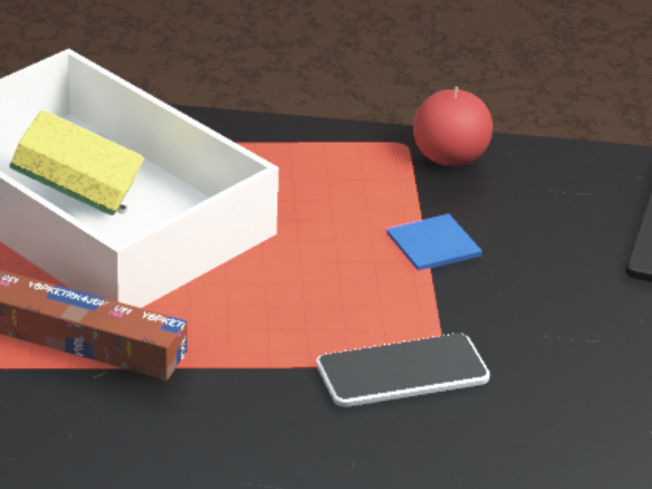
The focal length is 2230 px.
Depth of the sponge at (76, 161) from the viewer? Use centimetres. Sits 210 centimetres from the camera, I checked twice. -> The answer is 210 centimeters.
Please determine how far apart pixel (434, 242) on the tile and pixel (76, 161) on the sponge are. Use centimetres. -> I get 35 centimeters.
